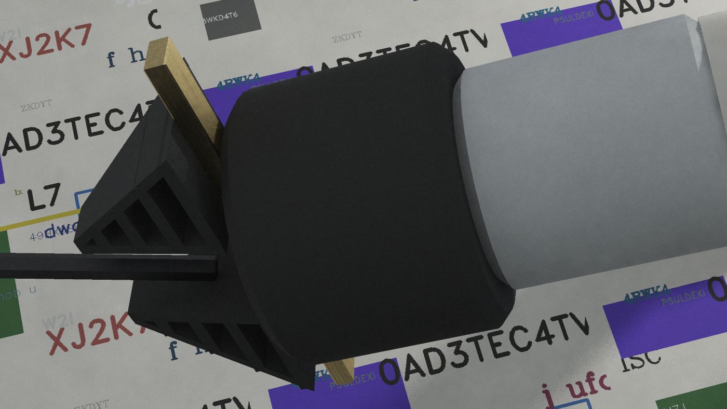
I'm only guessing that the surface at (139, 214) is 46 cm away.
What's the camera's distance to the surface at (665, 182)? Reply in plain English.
Close to 31 cm.
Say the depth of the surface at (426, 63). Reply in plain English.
33 cm.
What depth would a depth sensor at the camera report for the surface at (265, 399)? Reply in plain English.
The camera is 75 cm from the surface at (265, 399).
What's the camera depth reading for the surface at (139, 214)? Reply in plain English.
Maybe 35 cm.
